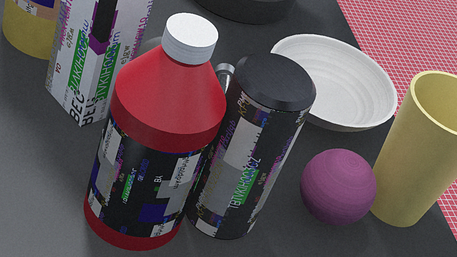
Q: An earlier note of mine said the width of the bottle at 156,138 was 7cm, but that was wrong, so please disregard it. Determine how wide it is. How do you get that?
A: Depth ≈ 47.0 cm
Endpoints: (107, 112), (210, 151)
Span in pixels = √((210 − 107)² + (151 − 112)²) = 110 px
Focal length ≈ 780 px
Actual span = depth × span in pixels / focal length = 47.0 × 110 / 780 = 6.6 cm
